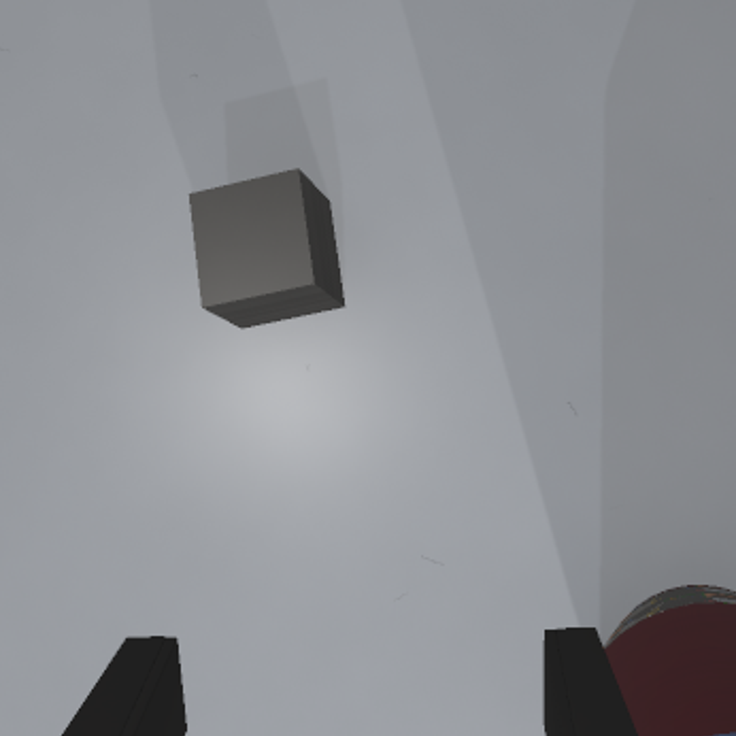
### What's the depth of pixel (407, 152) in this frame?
Looks like 0.344 m.

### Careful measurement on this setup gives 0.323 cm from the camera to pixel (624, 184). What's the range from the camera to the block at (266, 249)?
About 0.318 m.

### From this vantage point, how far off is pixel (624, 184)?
It looks closer to 0.323 m, so I'd double-check that 0.323 cm.

